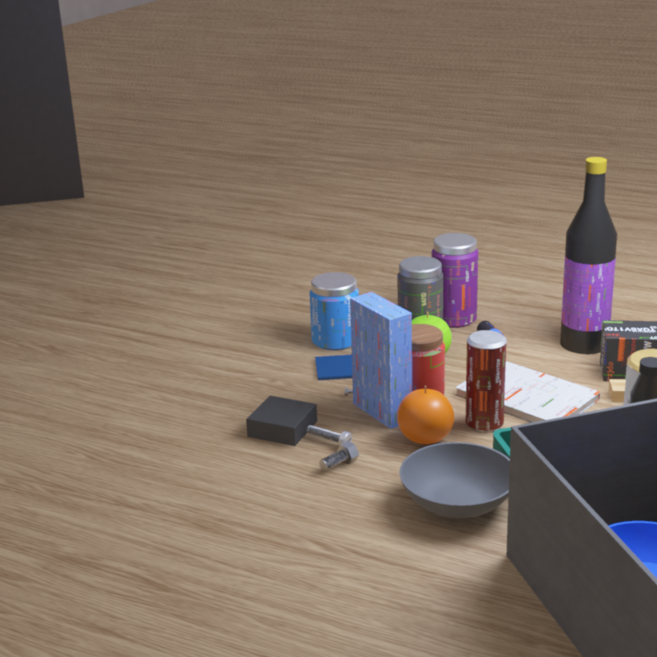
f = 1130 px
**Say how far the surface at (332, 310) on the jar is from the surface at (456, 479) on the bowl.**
Close to 0.43 m.

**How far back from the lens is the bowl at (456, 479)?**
I'd estimate 1.44 m.

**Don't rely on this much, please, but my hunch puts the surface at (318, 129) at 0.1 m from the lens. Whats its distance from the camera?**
Its depth is about 3.04 m.

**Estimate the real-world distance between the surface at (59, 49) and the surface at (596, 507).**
Around 1.64 m.

